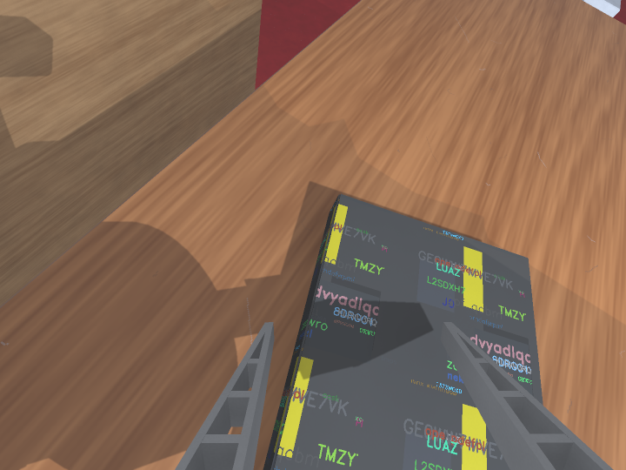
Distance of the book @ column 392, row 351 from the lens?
The camera is 158 mm from the book @ column 392, row 351.
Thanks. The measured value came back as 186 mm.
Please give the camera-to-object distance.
Using the given value, 186 mm.
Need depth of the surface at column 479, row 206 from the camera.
That's 290 mm.
